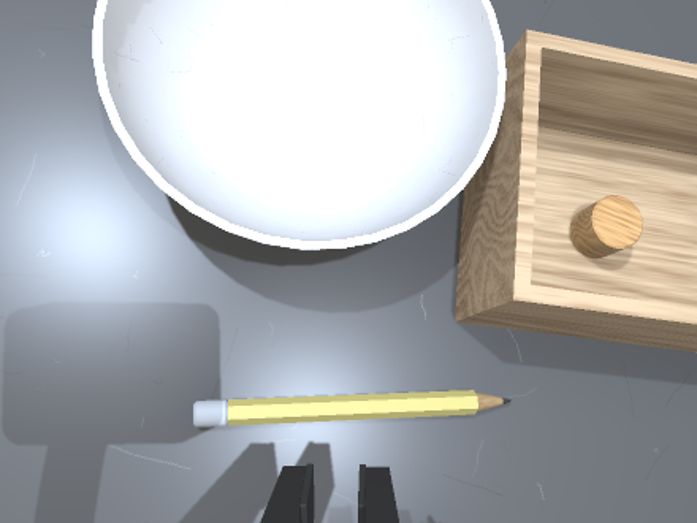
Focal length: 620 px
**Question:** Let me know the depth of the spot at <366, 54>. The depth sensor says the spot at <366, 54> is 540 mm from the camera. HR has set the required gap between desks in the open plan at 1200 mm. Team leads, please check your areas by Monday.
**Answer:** The answer is 540 mm.

